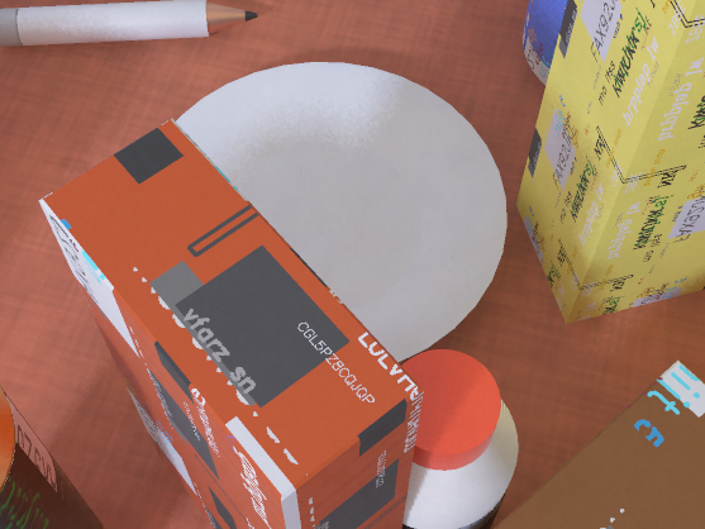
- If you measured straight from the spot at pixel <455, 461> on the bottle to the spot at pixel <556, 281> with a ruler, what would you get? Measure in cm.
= 14.1
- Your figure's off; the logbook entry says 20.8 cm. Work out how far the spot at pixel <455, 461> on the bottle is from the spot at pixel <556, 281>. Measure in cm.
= 20.8
